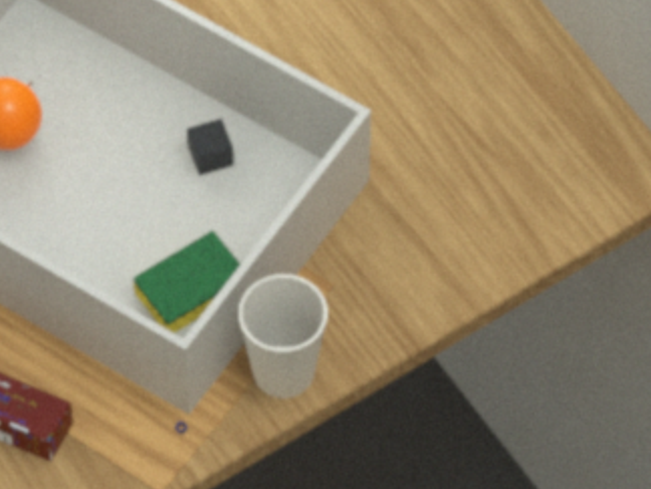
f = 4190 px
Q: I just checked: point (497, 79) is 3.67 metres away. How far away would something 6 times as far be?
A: 22.02 metres.
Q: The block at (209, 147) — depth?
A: 3.59 metres.
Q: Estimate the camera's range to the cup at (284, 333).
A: 3.51 metres.
